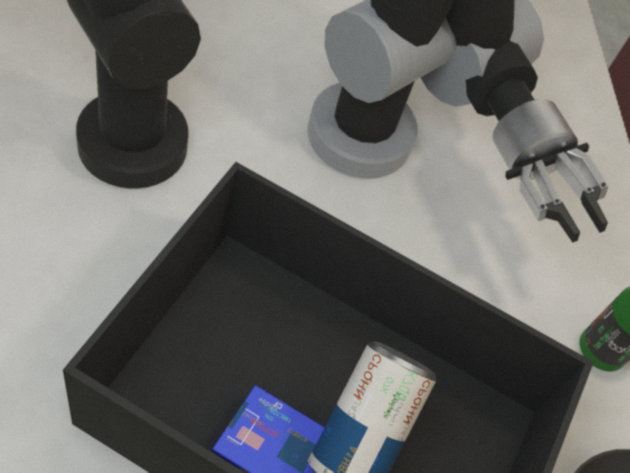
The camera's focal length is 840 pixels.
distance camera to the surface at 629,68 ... 59.6 inches.
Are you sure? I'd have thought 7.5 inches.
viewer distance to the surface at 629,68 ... 59.6 inches.
